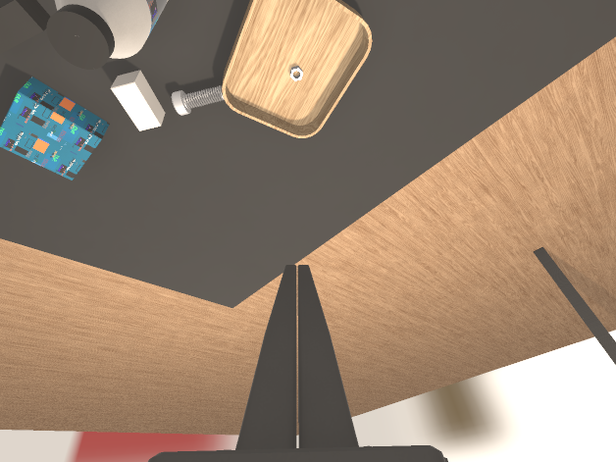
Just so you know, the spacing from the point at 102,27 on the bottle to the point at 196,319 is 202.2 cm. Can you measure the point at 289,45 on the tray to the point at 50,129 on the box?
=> 26.9 cm
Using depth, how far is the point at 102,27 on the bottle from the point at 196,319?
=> 202.2 cm
